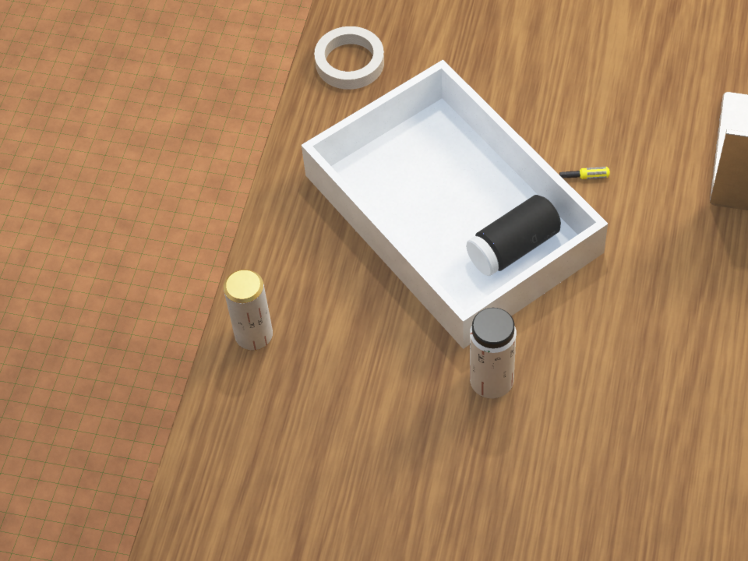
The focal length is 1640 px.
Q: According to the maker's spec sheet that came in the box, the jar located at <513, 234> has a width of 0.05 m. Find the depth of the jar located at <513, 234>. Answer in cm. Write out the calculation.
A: True size = 5.0 cm, as given
Endpoints: (501, 216), (526, 253)
Size in pixels = sqrt((526 - 501)^2 + (253 - 216)^2) = 45 px
Depth = focal length * true size / size in pixels = 1640 * 5.0 / 45 = 182.2 cm
